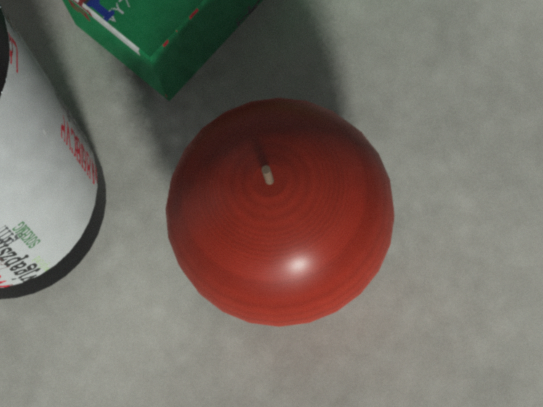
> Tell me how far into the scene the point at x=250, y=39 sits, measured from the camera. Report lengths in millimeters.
547 mm
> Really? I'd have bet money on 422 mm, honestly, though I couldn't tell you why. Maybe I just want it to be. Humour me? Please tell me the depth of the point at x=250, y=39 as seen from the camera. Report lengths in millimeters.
547 mm
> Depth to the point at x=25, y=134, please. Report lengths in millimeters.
440 mm
